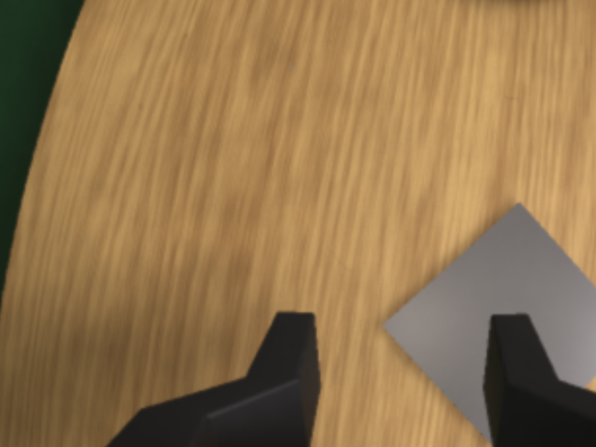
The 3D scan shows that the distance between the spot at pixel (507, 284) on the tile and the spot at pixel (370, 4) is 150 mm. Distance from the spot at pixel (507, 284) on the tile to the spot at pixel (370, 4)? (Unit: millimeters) 150
